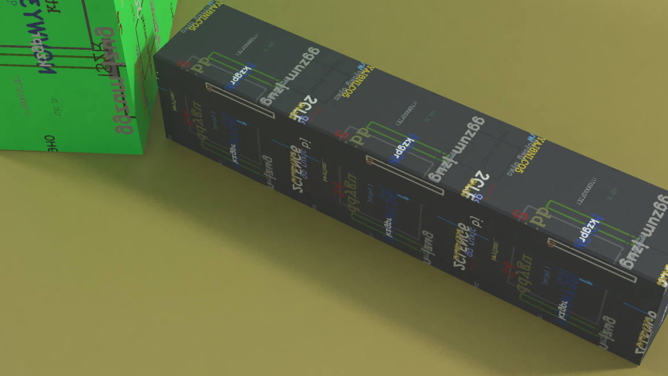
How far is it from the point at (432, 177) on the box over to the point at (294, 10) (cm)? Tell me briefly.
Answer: Looks like 15.2 cm.
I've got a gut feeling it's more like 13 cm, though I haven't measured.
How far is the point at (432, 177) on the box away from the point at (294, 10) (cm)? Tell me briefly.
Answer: The distance is about 15.2 cm.
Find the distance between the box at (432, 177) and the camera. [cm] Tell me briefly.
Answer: Close to 38.8 cm.
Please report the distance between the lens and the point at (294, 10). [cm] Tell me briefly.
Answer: Approximately 51.2 cm.
